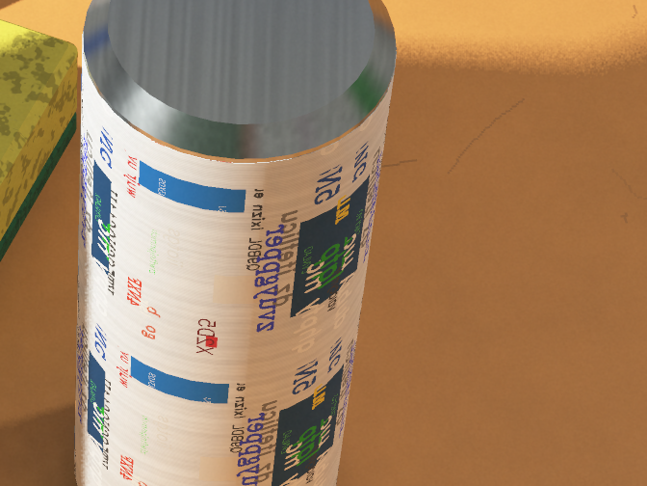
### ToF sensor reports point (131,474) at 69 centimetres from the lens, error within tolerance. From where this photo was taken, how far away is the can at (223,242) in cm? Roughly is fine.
Approx. 62 centimetres

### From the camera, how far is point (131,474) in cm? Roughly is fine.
69 centimetres

